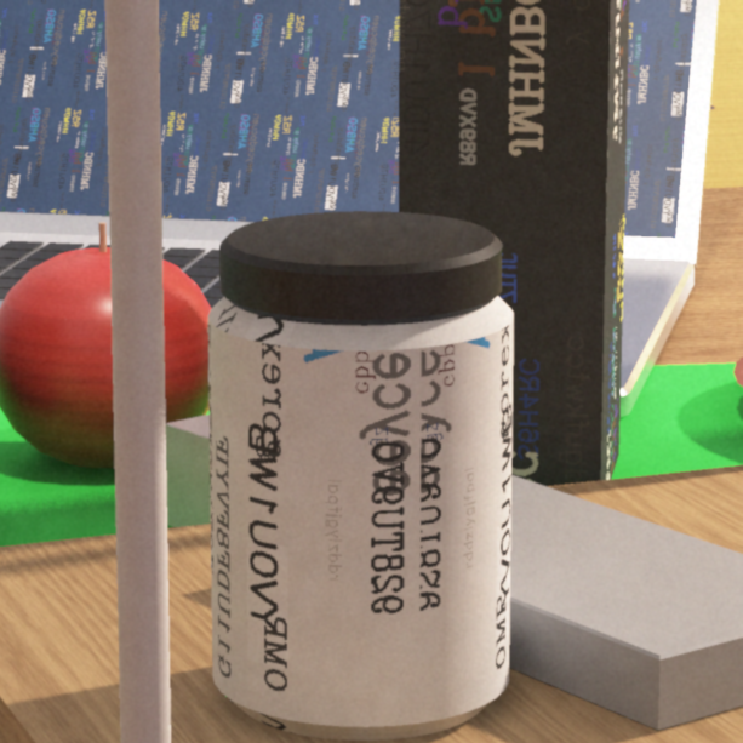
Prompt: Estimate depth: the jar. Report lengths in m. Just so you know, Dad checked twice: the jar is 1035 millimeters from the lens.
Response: 1.035

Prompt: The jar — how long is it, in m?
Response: 0.191

